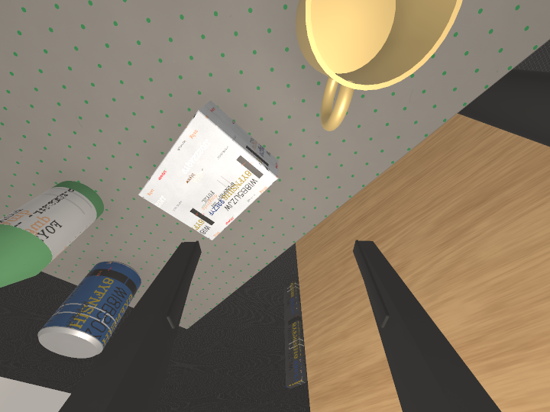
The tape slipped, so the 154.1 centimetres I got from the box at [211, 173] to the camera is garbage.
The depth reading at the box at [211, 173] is 22.6 centimetres.
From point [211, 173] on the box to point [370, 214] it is 66.7 centimetres.
